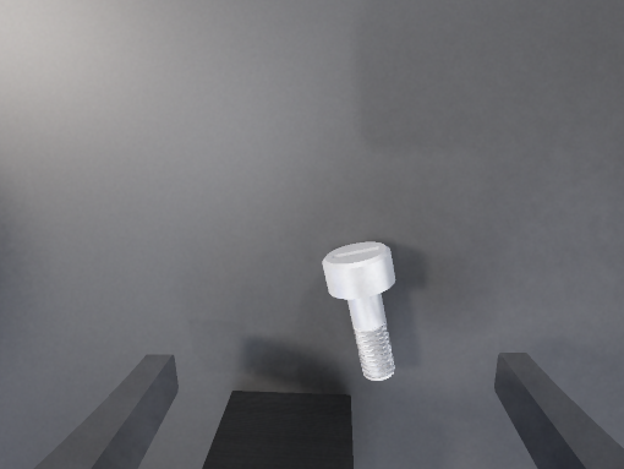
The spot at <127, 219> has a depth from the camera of 12.9 cm.
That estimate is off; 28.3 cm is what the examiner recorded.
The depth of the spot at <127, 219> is 28.3 cm.
